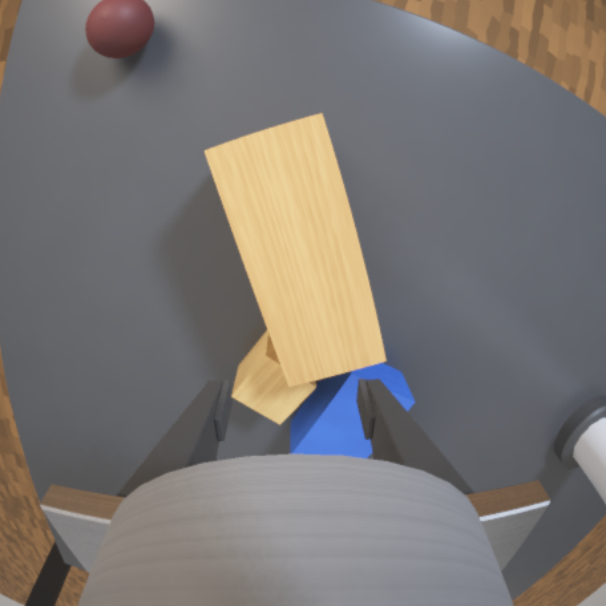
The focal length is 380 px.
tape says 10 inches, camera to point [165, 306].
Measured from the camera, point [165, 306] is 10 inches away.
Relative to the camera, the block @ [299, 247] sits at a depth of 6.8 inches.
